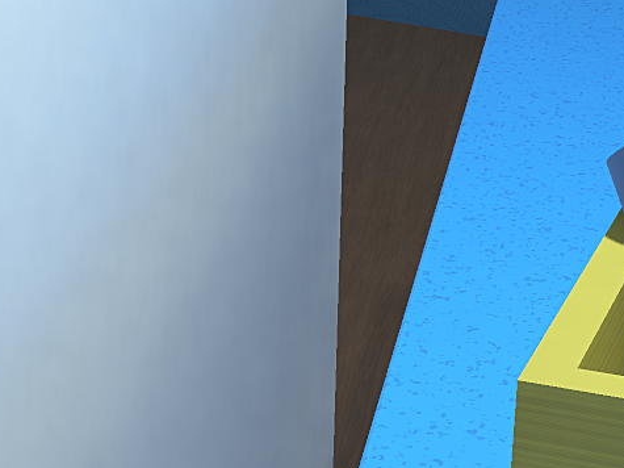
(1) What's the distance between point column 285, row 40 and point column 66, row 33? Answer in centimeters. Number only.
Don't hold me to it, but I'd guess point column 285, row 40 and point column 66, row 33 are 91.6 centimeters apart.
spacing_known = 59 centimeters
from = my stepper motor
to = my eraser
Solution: 71.8
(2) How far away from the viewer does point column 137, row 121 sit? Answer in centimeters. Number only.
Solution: 119.7
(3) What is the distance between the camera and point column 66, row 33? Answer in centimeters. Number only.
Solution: 102.5
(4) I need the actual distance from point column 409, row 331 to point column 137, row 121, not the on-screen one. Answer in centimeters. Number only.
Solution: 23.1
